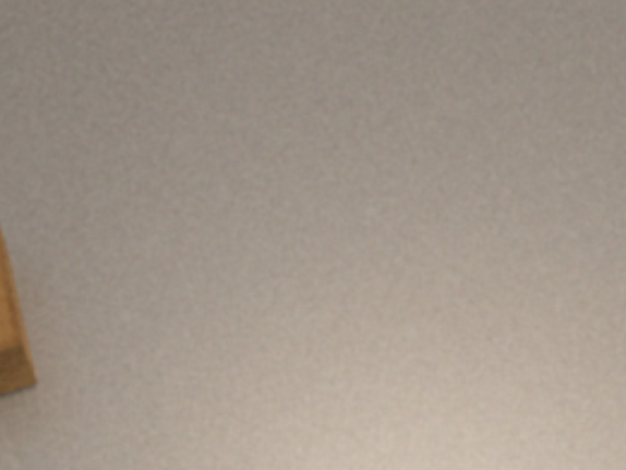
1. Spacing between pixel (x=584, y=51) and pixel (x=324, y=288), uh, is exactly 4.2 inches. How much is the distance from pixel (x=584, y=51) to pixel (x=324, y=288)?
4.2 inches
